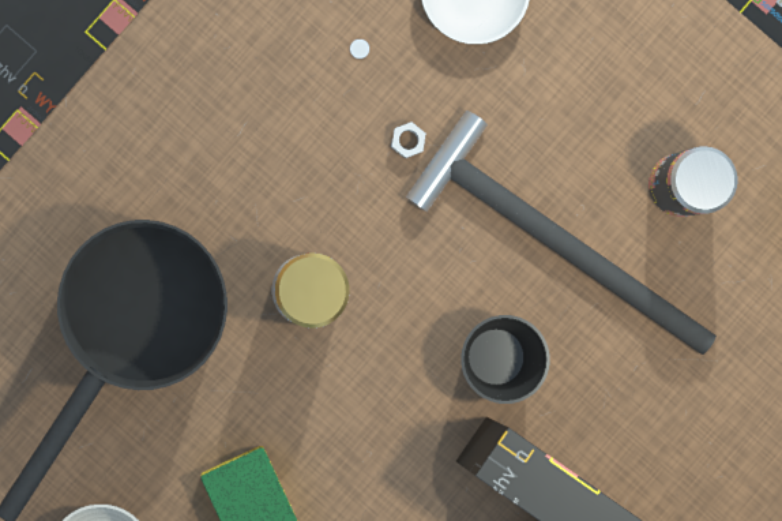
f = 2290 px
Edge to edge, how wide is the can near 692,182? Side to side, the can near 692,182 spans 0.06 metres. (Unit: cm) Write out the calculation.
Real size = 6.0 cm, as given
So the width is 6.0 cm.
